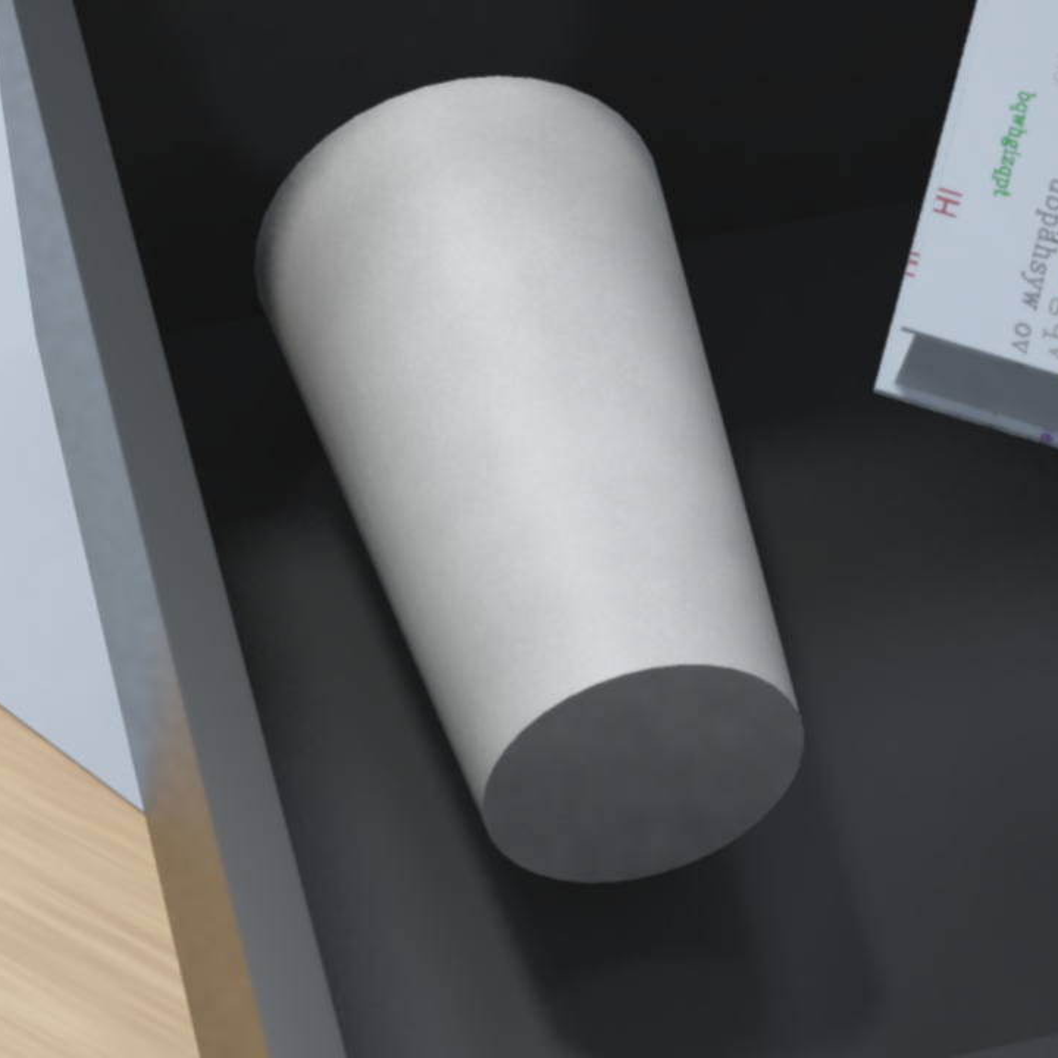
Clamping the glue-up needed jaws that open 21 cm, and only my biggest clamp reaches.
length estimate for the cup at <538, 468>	12 cm
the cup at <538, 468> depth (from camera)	53 cm
